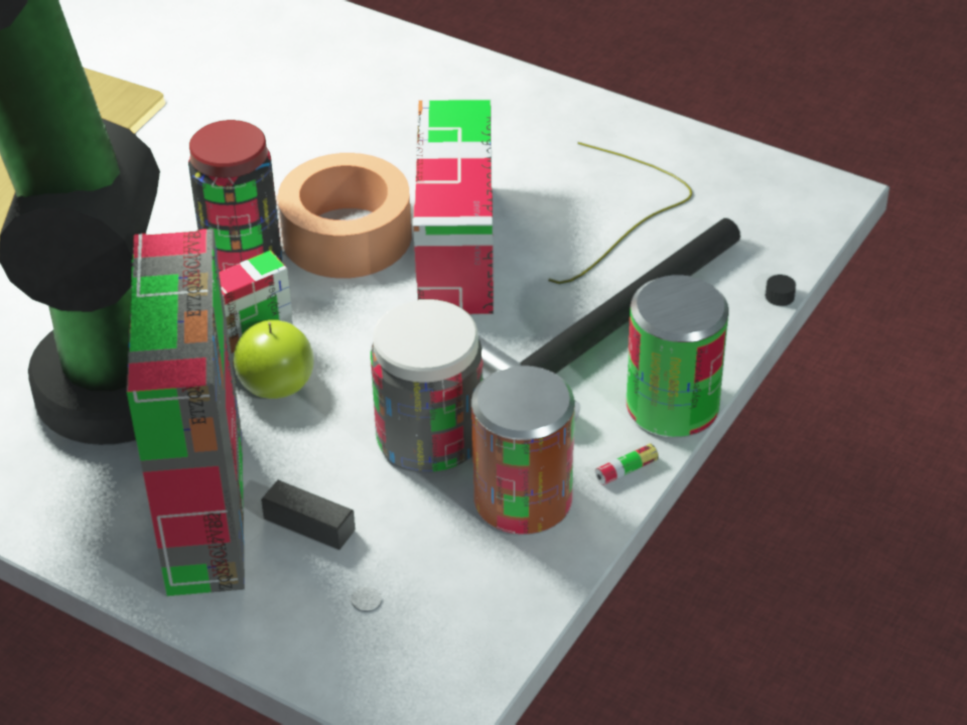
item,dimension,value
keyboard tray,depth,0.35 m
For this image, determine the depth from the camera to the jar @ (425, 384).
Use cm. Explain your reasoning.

Actual size ≈ 7.9 cm
Edges: (372, 388), (477, 384)
Size in pixels = √((477 − 372)² + (388 − 384)²) = 105 px
Focal length ≈ 1940 px
Depth = focal length × actual size / size in pixels = 1940 × 7.9 / 105 = 146.0 cm
